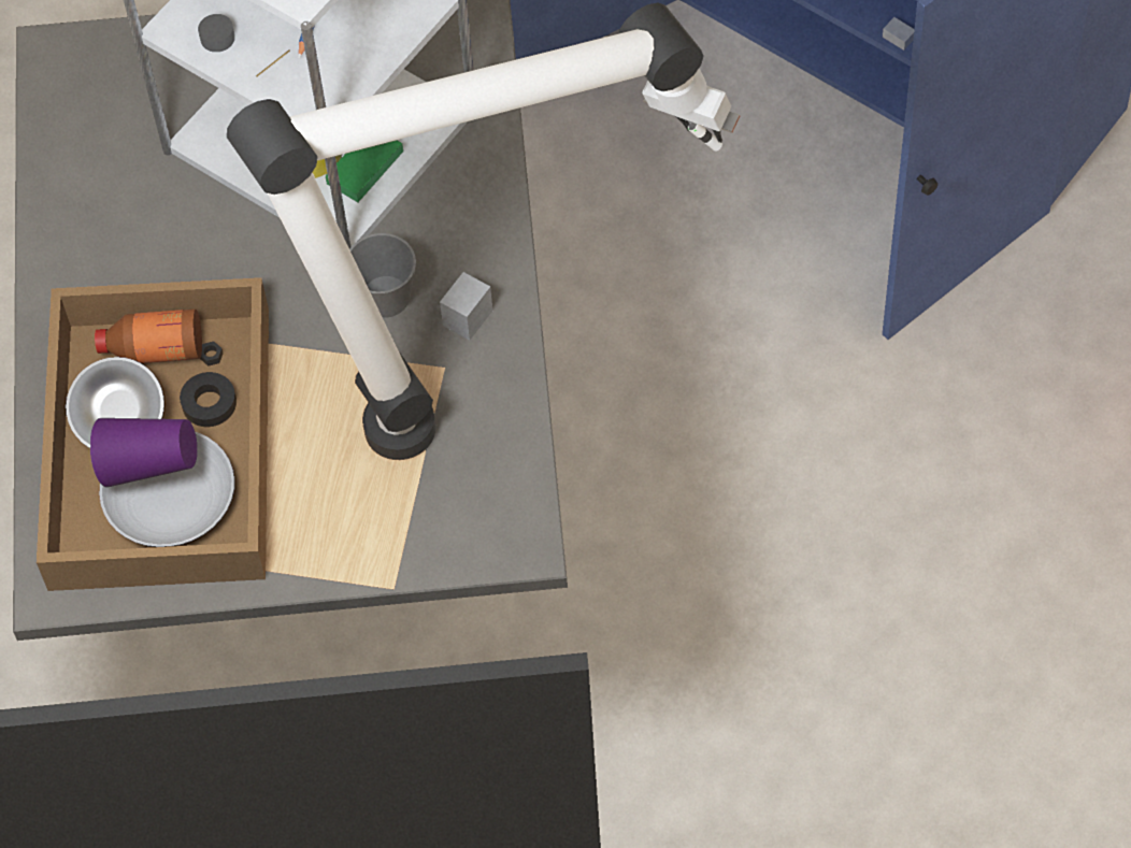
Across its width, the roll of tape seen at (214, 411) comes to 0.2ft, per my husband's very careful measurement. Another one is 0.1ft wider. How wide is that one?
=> 0.3ft.
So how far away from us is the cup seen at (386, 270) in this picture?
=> 11.1ft.
